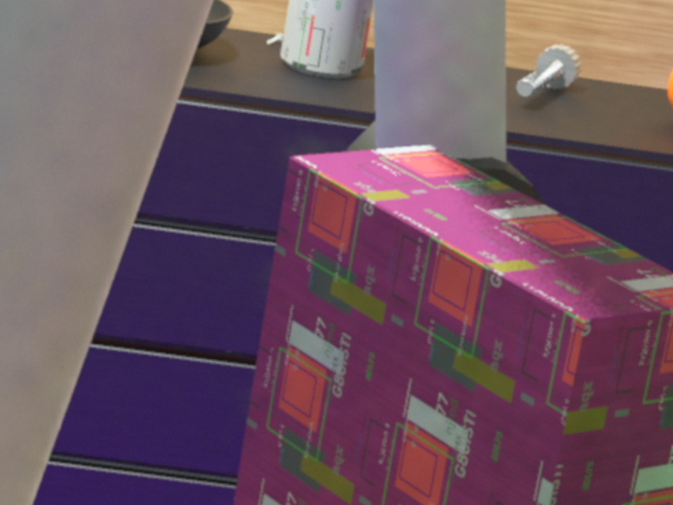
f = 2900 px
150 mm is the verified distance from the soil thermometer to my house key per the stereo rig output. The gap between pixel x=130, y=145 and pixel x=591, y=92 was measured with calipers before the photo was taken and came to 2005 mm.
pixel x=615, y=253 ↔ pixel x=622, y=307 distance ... 49 mm
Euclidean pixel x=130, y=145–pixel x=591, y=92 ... 2005 mm
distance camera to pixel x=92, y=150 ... 523 mm
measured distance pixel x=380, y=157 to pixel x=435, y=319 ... 86 mm
